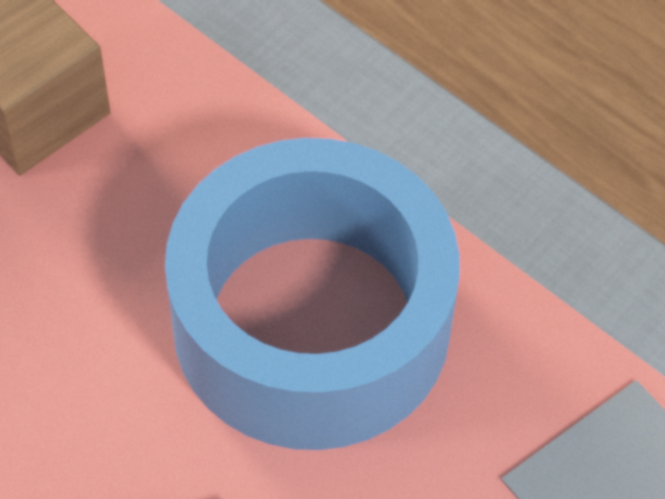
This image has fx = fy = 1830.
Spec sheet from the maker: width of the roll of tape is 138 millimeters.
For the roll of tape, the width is 138 millimeters.
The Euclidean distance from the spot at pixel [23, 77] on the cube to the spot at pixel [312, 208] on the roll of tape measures 162 millimeters.
